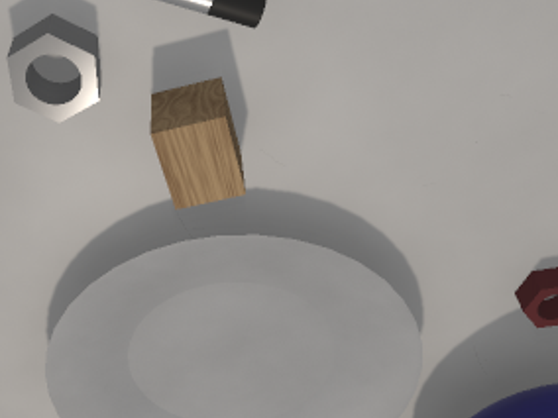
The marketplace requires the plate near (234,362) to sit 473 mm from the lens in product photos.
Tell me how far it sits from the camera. About 428 mm.
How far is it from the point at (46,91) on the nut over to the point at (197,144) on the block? About 63 mm.
